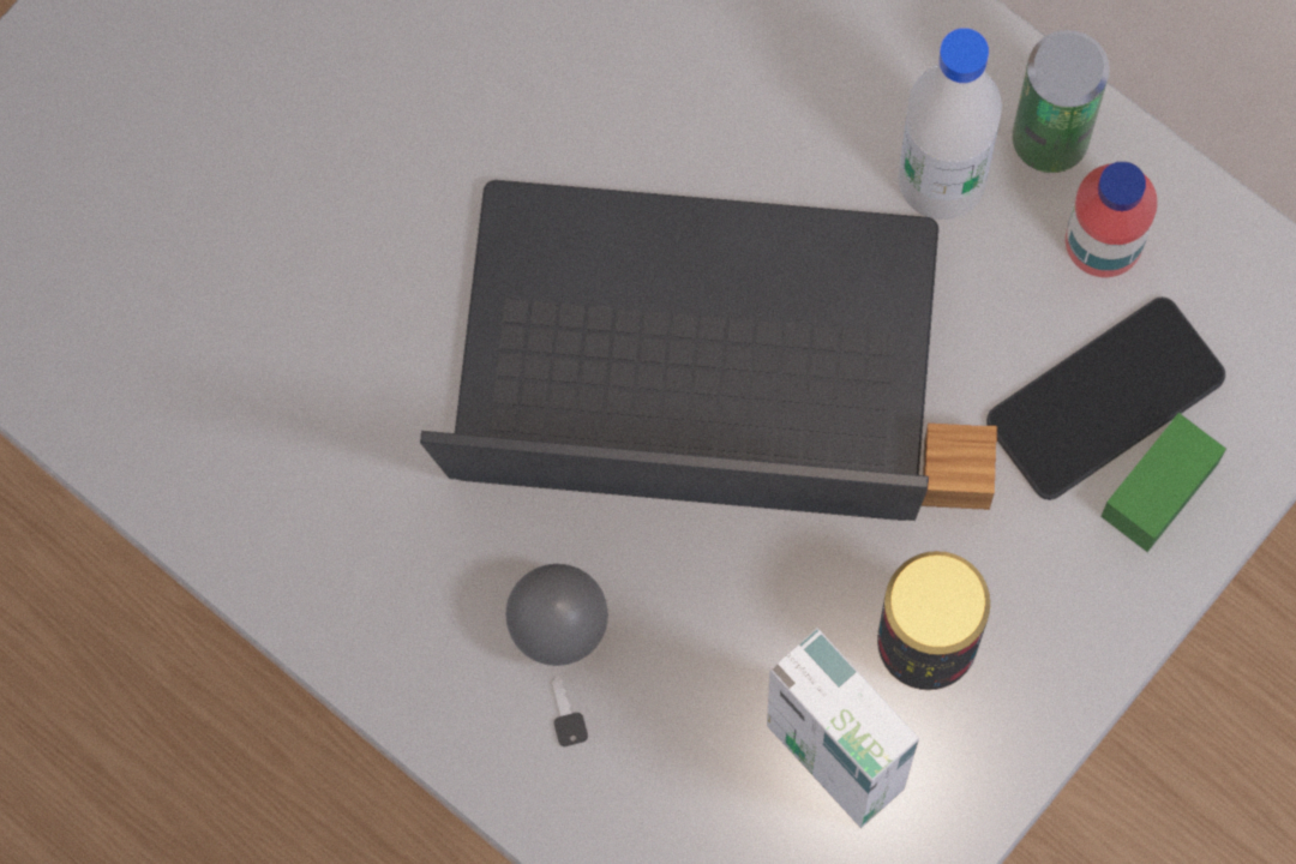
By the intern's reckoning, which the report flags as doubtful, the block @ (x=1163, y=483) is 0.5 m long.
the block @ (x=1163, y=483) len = 0.08 m
